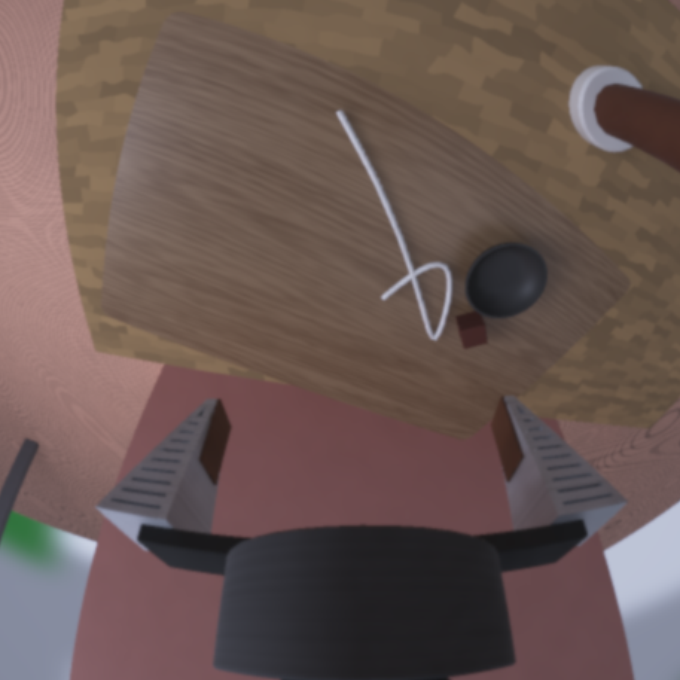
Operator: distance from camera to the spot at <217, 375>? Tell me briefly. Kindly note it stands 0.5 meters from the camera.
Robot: 0.5 meters.
